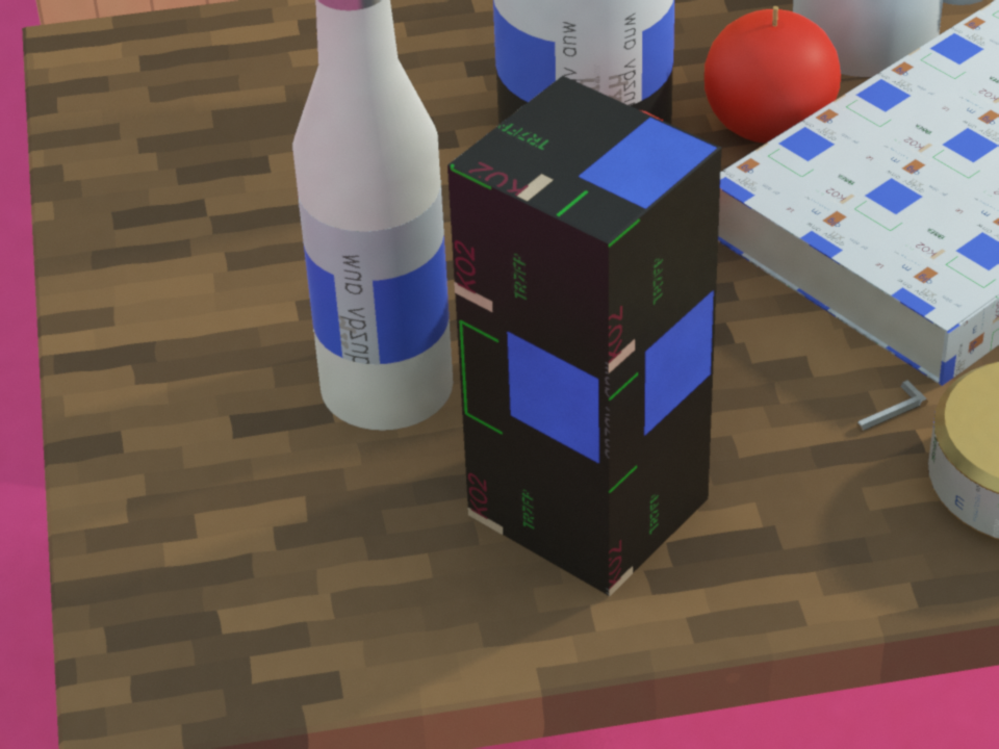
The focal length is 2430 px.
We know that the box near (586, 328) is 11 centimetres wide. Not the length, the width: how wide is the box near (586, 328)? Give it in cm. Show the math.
Real size ≈ 11.0 cm (given)
No estimate is needed, so the answer is 11.0 cm.
